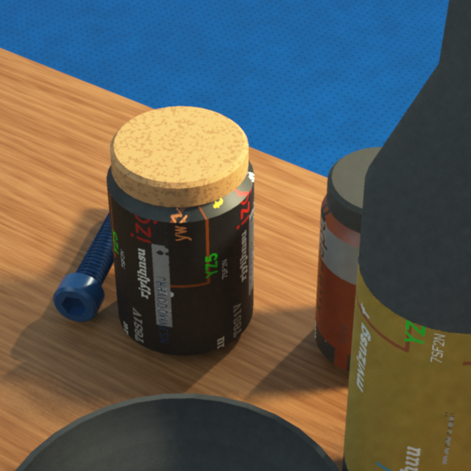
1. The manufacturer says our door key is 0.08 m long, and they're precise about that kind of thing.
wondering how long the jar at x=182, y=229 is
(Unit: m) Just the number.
0.126
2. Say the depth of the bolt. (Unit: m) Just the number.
0.649
